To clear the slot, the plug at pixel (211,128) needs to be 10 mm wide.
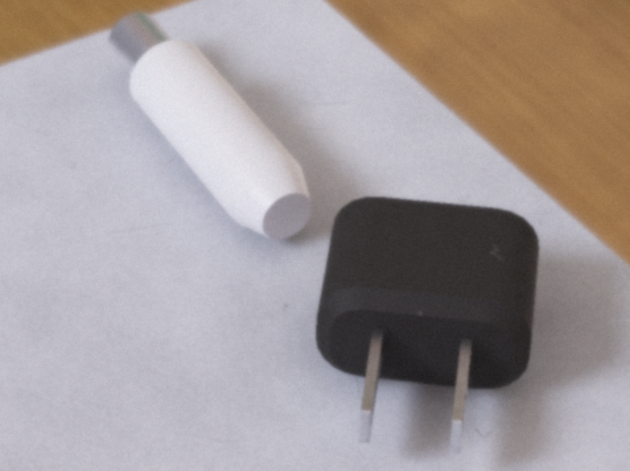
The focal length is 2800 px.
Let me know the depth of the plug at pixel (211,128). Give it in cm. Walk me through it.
Real span: about 1.3 cm
Edge pixels: (178, 152), (241, 97)
Span in pixels = sqrt((241 - 178)^2 + (152 - 97)^2) = 84 px
Depth = focal length * real span / span in pixels = 2800 * 1.3 / 84 = 43.3 cm
